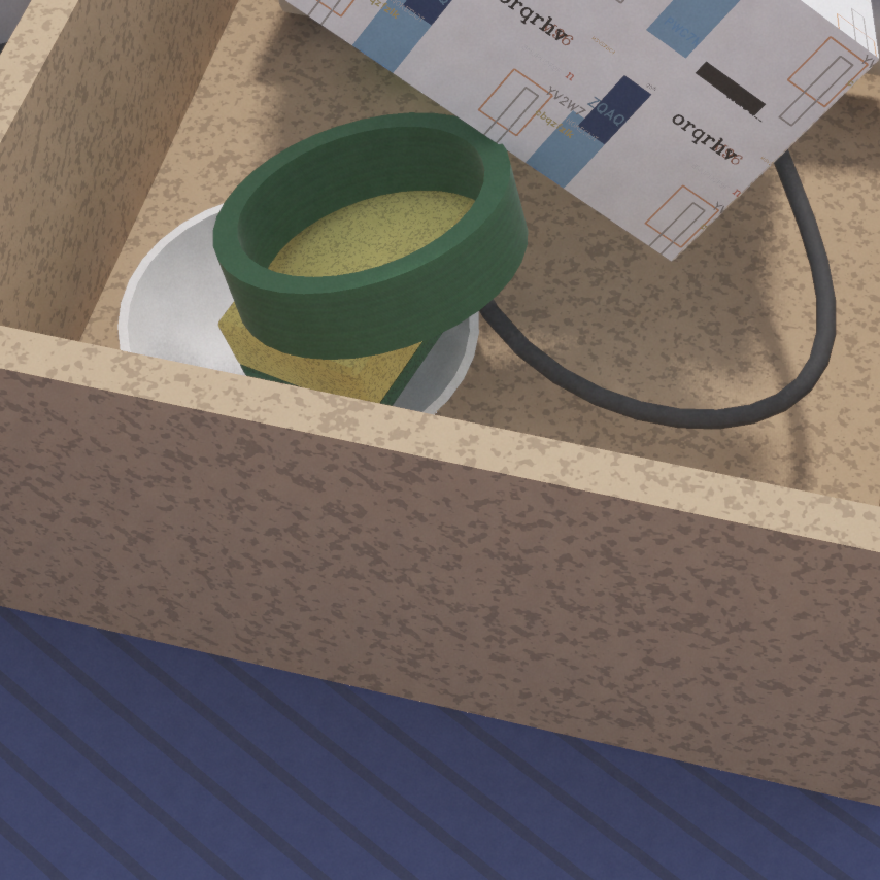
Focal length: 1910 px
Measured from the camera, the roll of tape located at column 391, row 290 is 53 centimeters away.
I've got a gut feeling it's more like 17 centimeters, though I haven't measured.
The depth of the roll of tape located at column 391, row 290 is 53 centimeters.
